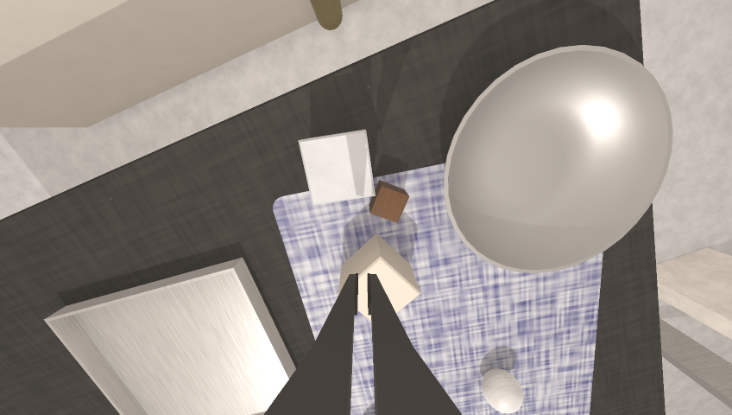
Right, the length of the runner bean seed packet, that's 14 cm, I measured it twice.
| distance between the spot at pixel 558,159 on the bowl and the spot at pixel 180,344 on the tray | 40 cm |
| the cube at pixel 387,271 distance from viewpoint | 20 cm |
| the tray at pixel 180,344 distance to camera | 27 cm |
